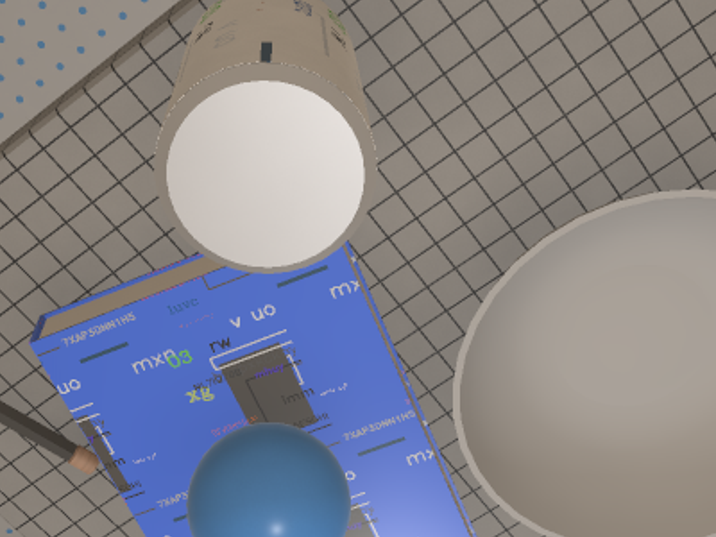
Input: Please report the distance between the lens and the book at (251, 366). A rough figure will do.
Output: 47 cm
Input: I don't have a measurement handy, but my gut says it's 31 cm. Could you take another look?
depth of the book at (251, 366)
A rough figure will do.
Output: 47 cm
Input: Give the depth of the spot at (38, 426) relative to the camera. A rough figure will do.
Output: 50 cm
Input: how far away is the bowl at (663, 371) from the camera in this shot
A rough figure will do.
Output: 51 cm
